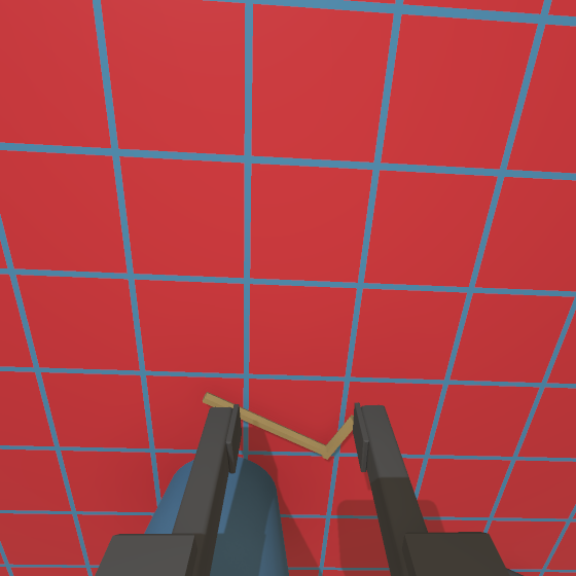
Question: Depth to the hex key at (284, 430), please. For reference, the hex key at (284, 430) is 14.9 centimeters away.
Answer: 14.9 centimeters.

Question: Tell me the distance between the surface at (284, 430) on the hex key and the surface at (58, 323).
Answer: Approx. 9.9 centimeters.

